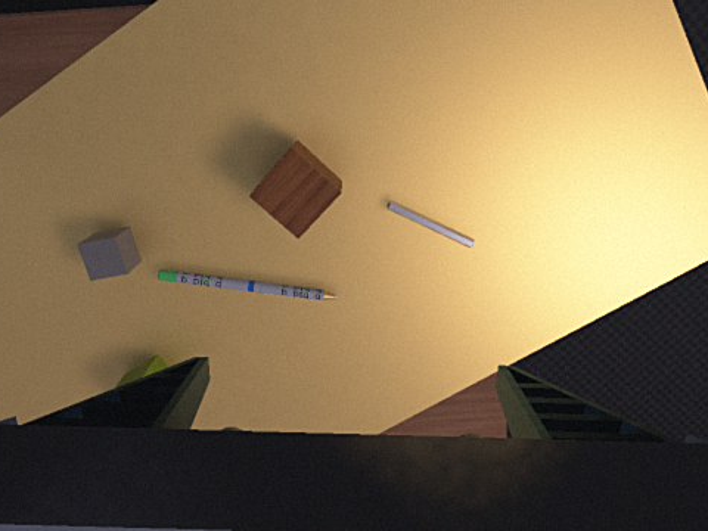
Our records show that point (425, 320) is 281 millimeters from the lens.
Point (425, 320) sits 281 millimeters from the camera.
